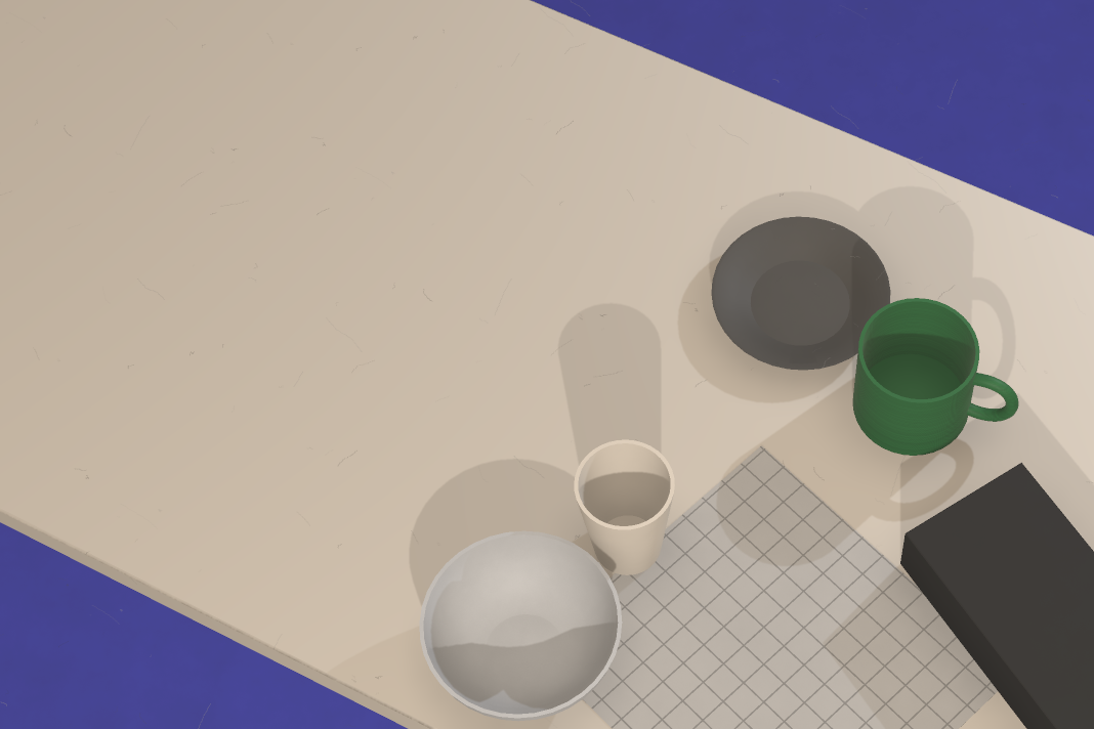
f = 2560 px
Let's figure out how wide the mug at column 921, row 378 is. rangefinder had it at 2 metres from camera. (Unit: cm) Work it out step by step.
Depth ≈ 200.0 cm, as given
Endpoints: (853, 404), (978, 347)
Size in the image = √((978 − 853)² + (404 − 347)²) = 137 px
True size = depth × size in the image / focal length = 200.0 × 137 / 2560 = 10.7 cm
